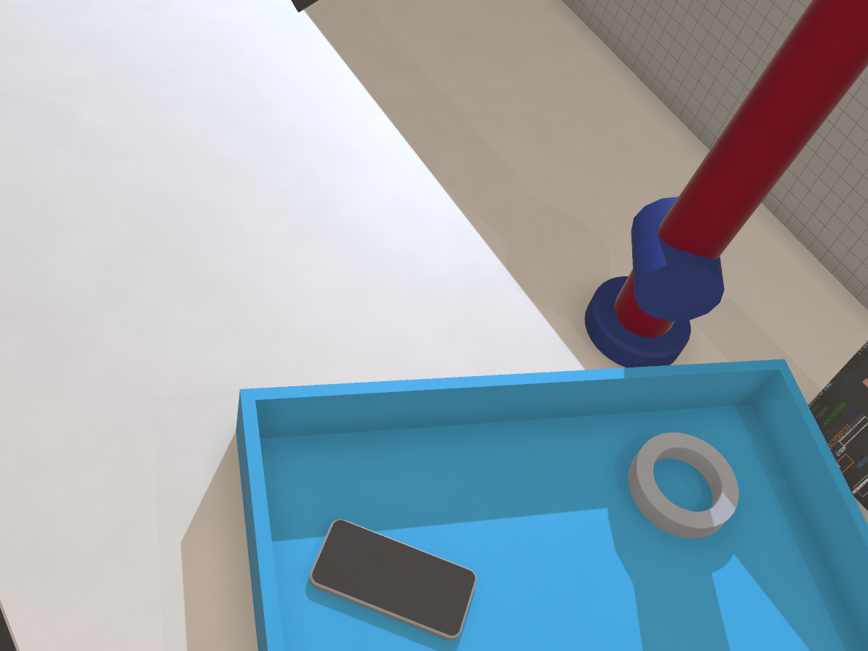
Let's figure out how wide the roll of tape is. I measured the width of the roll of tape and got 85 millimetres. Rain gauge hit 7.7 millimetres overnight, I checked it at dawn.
85 millimetres.
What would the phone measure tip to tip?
114 millimetres.
